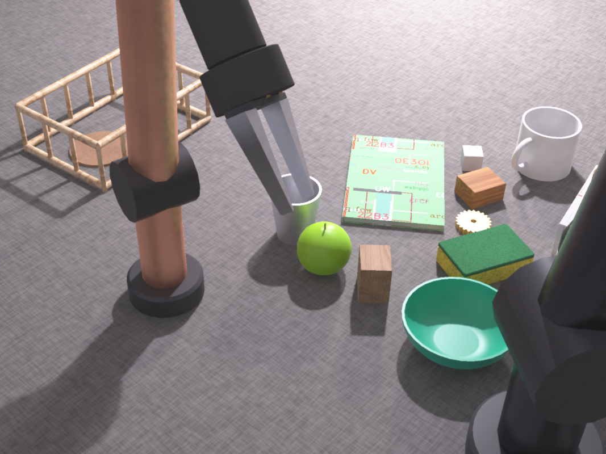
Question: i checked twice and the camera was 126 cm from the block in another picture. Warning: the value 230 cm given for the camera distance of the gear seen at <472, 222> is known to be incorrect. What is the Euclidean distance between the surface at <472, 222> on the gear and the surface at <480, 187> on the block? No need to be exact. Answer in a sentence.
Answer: They're about 6 cm apart.

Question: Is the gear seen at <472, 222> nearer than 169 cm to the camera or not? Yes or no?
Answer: Yes

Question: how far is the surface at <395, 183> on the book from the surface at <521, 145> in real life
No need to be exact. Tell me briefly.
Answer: Looks like 19 cm.

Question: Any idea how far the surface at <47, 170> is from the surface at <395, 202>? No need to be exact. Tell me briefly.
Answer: Straight line: 53 cm.

